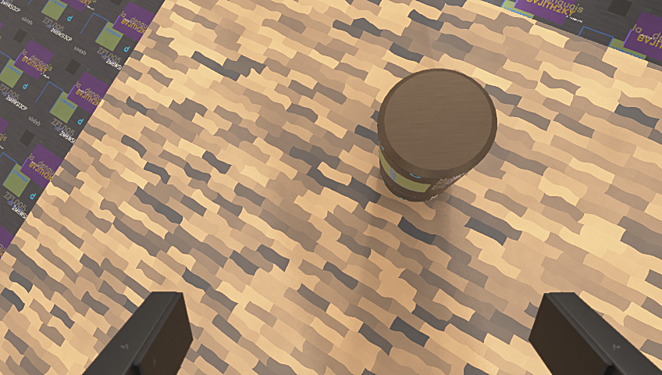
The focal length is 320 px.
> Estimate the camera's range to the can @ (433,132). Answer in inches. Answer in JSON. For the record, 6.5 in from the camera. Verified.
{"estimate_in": 6.5}
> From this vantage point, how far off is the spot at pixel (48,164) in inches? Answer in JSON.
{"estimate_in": 42}
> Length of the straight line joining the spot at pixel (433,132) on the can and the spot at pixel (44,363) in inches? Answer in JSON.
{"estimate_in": 15.9}
